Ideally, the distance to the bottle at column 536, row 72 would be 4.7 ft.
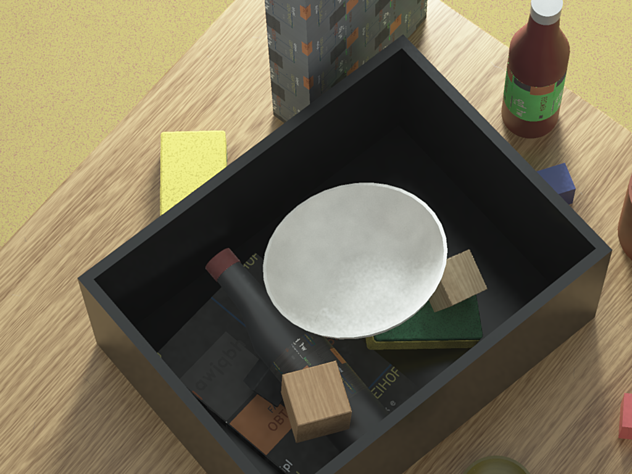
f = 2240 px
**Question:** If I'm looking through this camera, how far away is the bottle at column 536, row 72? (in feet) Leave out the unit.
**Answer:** 7.2

